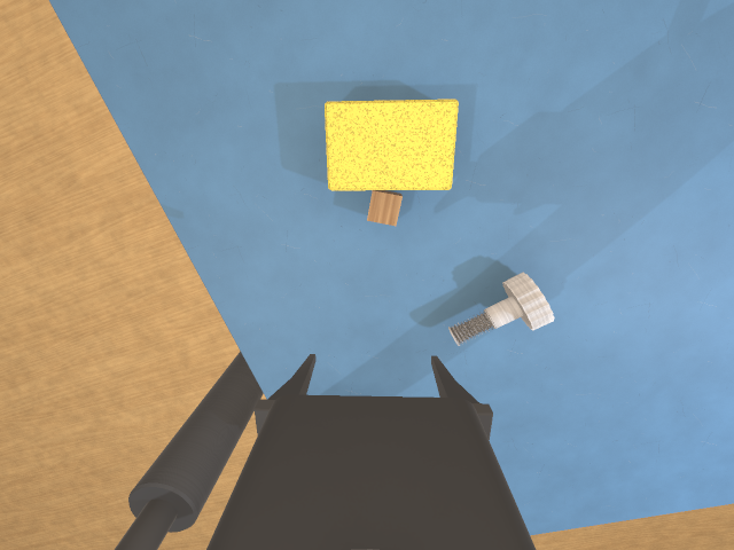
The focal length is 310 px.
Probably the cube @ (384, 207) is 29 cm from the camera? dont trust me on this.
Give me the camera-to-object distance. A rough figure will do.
Roughly 26 cm.
